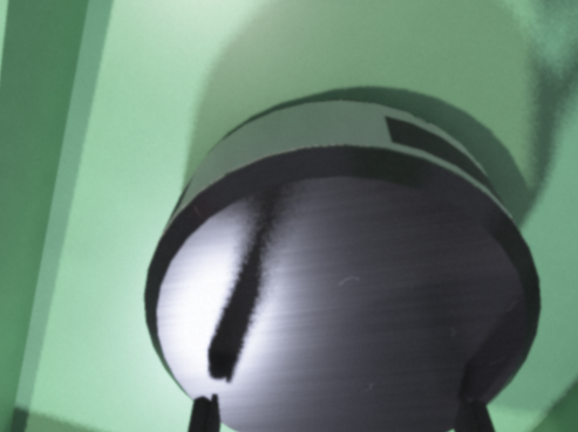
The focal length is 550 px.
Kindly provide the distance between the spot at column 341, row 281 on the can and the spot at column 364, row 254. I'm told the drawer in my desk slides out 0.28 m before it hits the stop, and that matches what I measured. 0.008 m
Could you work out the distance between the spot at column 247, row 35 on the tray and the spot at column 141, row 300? 0.082 m
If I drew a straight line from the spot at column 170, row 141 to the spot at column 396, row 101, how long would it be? 0.054 m
